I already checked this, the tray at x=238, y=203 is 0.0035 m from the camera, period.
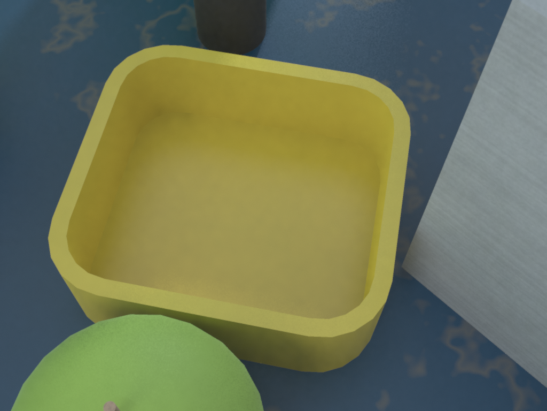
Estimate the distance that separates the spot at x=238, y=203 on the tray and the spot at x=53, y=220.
Around 0.064 m, point to point.
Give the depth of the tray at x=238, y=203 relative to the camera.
Roughly 0.241 m. The 0.0035 m figure must have the wrong number or unit.
